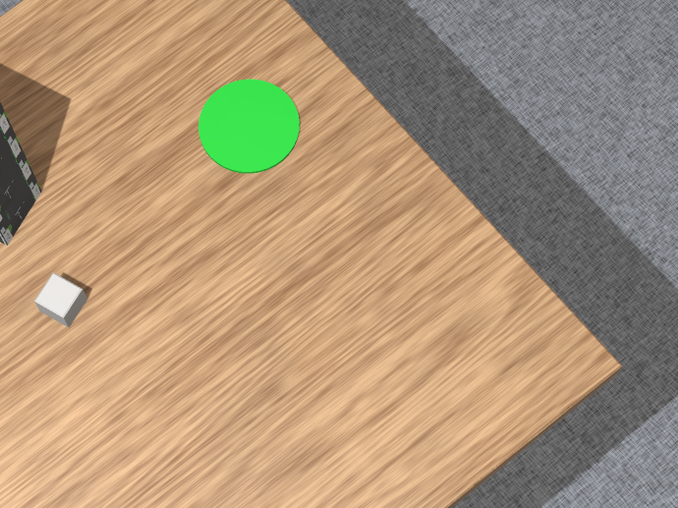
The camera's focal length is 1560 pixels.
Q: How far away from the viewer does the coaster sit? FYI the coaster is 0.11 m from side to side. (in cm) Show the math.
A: True size ~ 11.0 cm, as given
Opposite edges: (198, 126), (299, 126)
Size in pixels = 299 - 198 = 101 px
Distance from the camera = focal length * true size / size in pixels = 1560 * 11.0 / 101 = 169.9 cm
